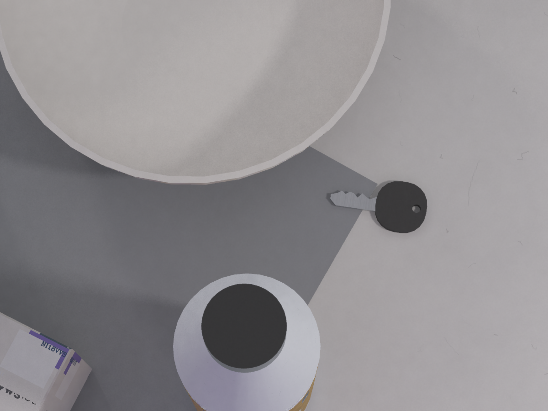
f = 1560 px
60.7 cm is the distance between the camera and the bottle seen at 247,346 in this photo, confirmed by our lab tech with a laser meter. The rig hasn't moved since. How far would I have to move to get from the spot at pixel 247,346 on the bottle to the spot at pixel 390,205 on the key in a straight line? It comes to 23.4 cm.
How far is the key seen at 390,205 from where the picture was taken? It's 82.3 cm away.
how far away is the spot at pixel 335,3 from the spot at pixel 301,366 I get 25.1 cm.
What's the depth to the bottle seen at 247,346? It's 60.7 cm away.
